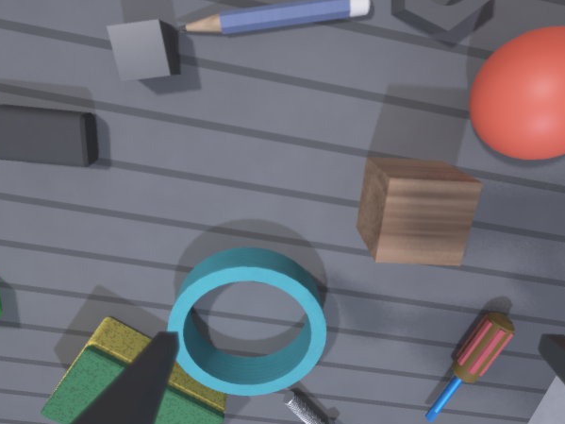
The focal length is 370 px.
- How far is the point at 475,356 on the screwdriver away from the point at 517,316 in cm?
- 4.1 cm.
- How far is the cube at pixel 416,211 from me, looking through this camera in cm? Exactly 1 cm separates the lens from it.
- 1 cm can't be right. It looks like about 17.5 cm.
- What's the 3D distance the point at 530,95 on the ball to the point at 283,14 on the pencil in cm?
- 11 cm.
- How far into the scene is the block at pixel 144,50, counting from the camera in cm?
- 16.4 cm.
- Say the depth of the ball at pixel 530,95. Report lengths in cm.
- 15.1 cm.
